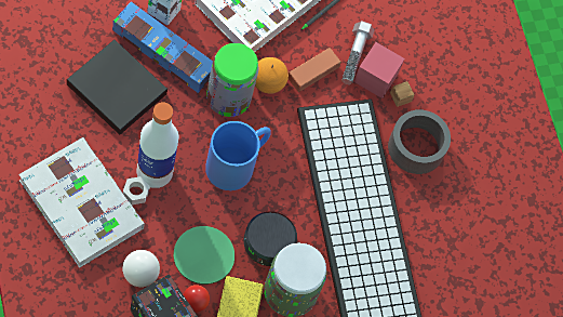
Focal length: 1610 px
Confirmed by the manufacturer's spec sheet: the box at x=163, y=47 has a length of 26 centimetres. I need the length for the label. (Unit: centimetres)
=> 26
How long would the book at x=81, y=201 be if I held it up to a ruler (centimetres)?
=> 25
